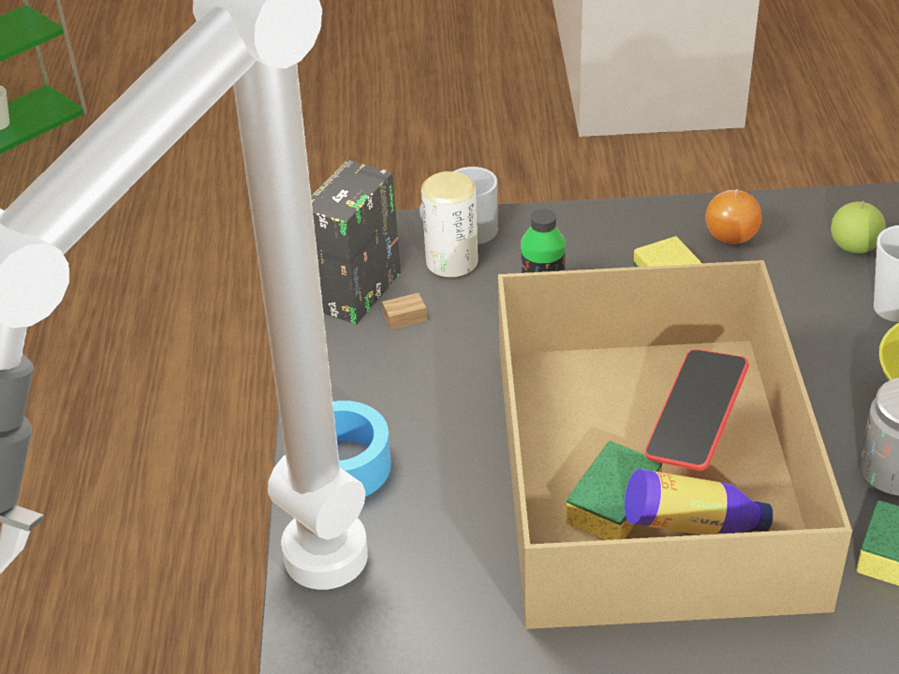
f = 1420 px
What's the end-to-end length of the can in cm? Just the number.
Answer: 13
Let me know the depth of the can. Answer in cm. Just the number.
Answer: 173
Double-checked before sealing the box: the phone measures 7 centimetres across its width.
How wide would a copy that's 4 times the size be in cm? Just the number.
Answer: 28
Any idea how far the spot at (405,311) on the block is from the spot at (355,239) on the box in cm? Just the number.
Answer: 11
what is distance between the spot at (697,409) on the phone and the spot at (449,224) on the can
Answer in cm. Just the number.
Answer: 41
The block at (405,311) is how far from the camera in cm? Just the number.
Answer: 172
